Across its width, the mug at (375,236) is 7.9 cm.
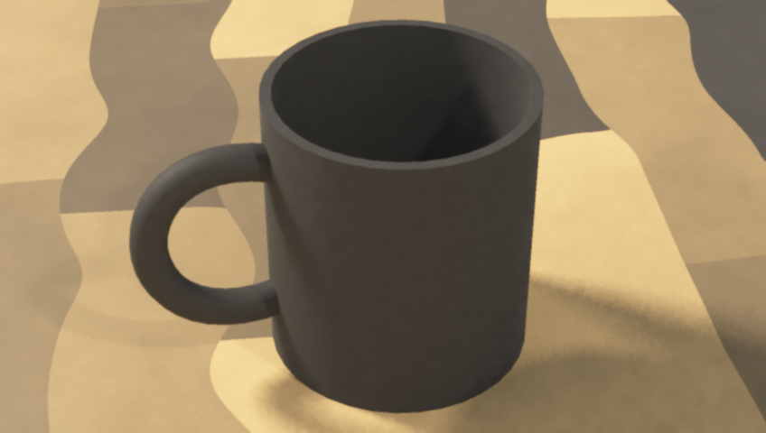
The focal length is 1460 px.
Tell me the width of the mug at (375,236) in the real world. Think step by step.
True size = 7.9 cm (as stated)
So the width is 7.9 cm.
